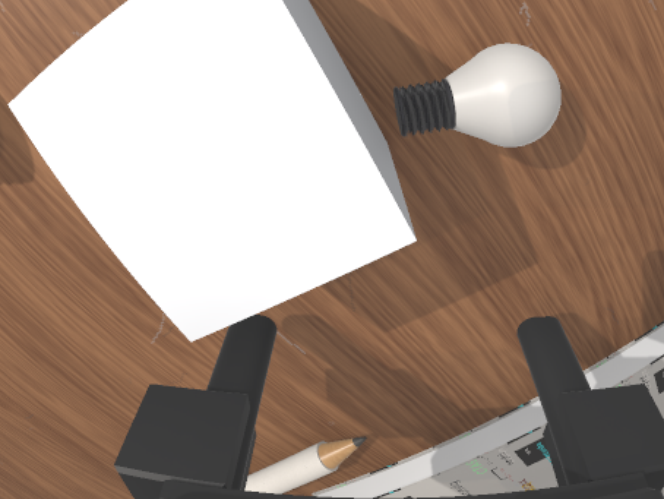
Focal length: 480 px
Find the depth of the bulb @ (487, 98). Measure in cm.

9.2 centimeters

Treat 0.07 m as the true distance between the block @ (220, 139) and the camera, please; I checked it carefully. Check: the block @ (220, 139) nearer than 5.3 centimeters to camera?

Nope

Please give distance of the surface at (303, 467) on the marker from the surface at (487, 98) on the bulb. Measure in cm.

15.4 centimeters

